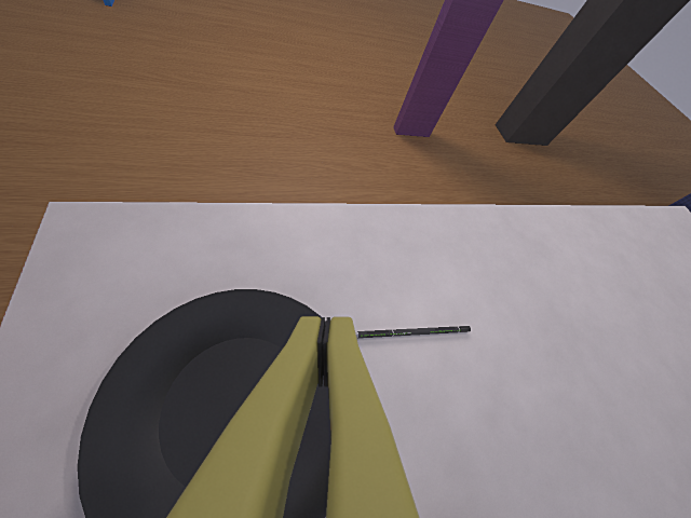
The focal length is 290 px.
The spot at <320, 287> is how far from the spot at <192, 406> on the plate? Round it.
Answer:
About 16 centimeters.
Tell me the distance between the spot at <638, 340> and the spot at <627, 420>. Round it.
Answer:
About 12 centimeters.
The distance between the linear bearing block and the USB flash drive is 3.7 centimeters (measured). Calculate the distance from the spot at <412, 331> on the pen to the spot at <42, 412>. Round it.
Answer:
About 32 centimeters.
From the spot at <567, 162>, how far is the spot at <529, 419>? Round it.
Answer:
About 243 centimeters.
